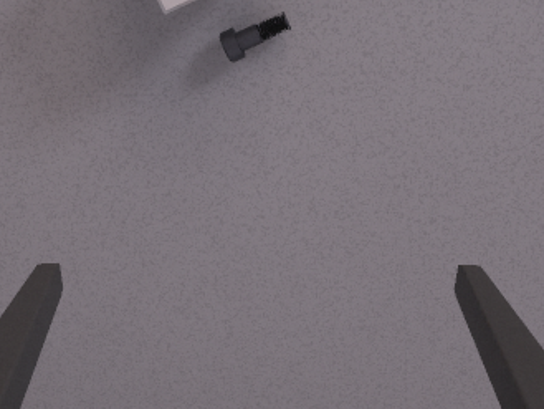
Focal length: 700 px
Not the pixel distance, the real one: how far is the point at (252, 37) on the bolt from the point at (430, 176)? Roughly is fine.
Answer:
The distance is about 10 cm.
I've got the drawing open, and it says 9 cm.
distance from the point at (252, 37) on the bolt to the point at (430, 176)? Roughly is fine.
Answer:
That's given as 9 cm.
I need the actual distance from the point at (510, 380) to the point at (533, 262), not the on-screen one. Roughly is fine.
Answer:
21 cm
